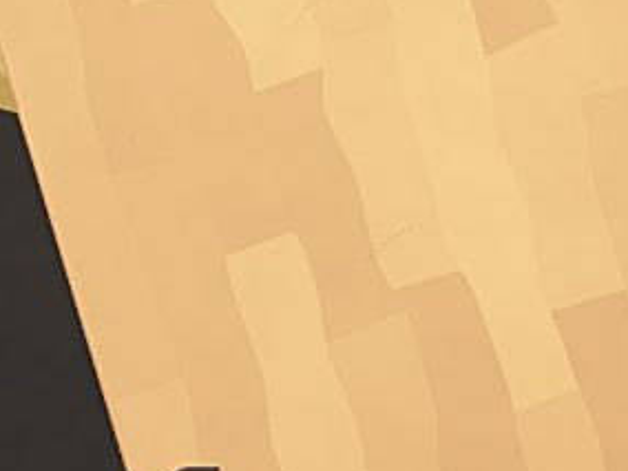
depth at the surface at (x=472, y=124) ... 33.5 cm
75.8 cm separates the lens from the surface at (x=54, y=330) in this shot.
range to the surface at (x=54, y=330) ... 75.8 cm
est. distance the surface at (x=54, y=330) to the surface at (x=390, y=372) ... 48.3 cm
